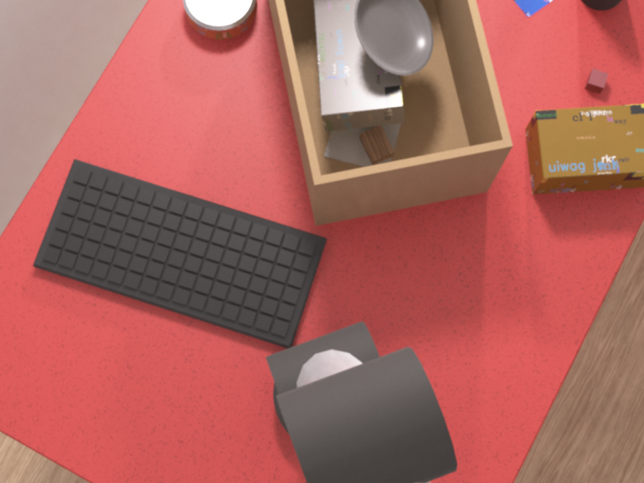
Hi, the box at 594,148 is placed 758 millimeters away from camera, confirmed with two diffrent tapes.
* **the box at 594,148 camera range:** 758 millimeters
